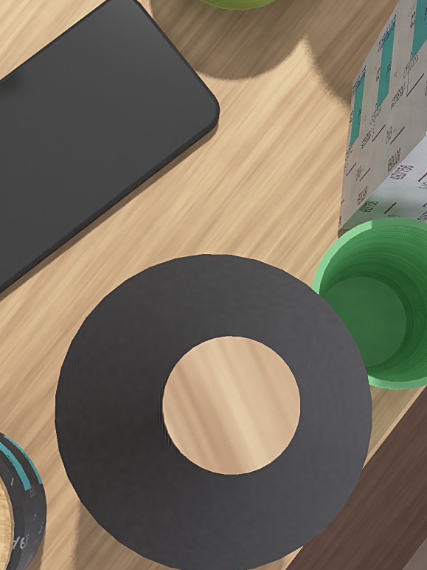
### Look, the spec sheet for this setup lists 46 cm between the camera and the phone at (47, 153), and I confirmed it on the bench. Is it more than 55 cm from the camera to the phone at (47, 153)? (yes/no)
no

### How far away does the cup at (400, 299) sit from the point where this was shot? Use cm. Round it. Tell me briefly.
The depth is 46 cm.

